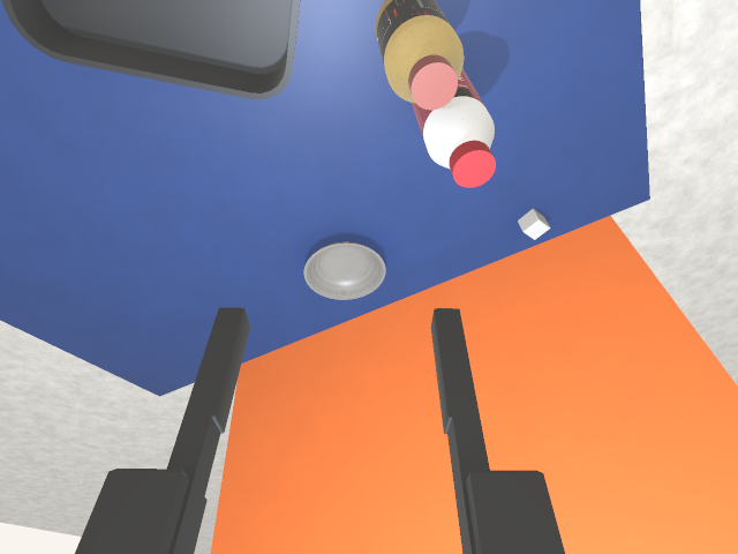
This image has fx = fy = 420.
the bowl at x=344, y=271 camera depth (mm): 555
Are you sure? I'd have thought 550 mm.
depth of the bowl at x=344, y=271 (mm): 555
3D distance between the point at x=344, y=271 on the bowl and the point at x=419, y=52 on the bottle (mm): 322
